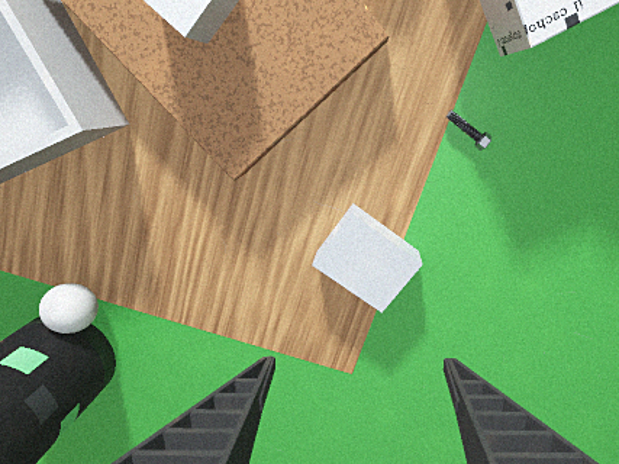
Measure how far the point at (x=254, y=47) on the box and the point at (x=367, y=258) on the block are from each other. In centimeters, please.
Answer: 13.2
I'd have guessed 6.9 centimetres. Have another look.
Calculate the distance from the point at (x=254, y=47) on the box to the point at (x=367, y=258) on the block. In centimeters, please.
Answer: 13.2
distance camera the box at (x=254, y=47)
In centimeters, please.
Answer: 24.7
